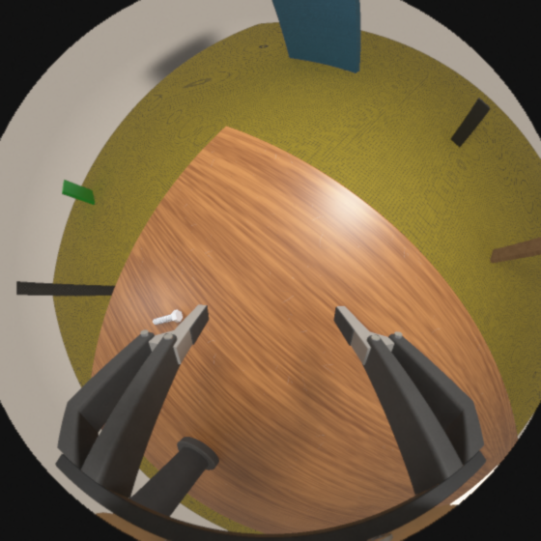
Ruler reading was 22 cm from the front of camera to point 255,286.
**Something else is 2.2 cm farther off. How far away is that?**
24.2 cm

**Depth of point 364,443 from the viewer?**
16.3 cm

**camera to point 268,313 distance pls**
21.4 cm

